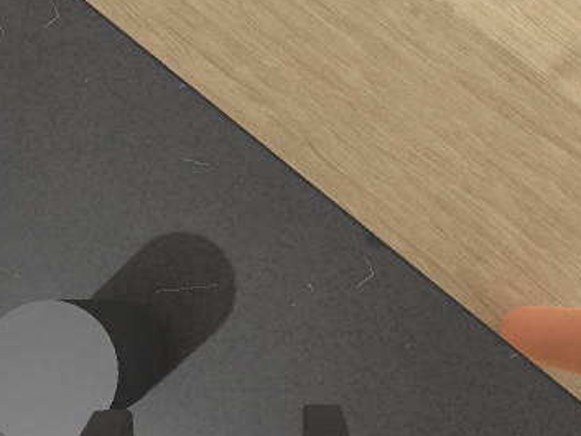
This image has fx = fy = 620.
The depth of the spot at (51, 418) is 19.4 centimeters.
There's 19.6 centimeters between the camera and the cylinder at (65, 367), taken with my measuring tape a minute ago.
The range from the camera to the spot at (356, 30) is 111.5 centimeters.
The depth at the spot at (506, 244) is 106.3 centimeters.
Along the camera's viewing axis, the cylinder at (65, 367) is 19.6 centimeters out.
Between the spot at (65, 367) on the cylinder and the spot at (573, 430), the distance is 20.3 centimeters.
